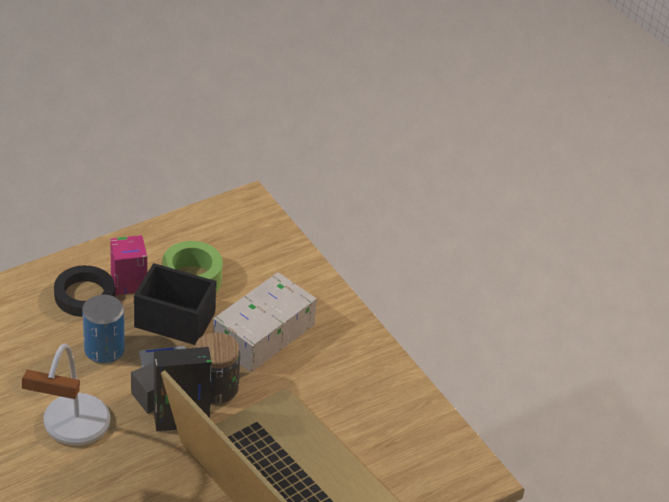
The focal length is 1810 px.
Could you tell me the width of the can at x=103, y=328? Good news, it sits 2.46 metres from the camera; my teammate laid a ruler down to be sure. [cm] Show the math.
Distance from the camera = 246.0 cm (from the question)
Edge pixels: (83, 328), (124, 328)
Span in pixels = 124 − 83 = 41 px
Actual span = distance from the camera × span in pixels / focal length = 246.0 × 41 / 1810 = 5.6 cm
